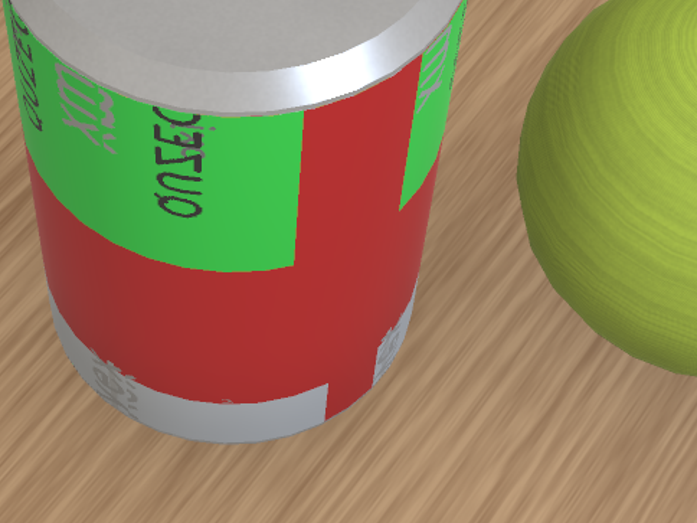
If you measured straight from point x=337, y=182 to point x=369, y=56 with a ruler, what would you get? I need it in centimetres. 2.5
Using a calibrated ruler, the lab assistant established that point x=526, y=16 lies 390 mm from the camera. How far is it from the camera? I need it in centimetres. 39
